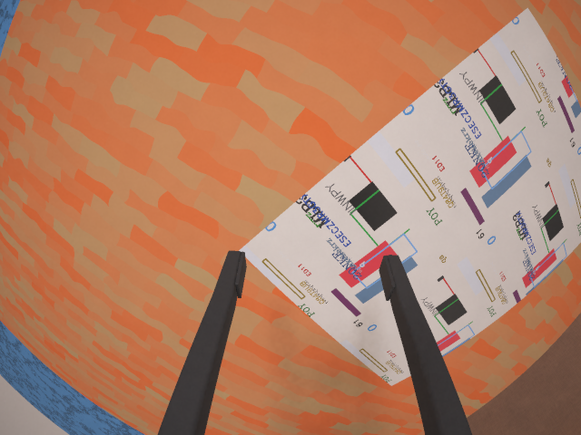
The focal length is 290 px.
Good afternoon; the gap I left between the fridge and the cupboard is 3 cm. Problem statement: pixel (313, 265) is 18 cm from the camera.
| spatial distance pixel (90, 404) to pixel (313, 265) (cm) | 223 |
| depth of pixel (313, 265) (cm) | 18 |
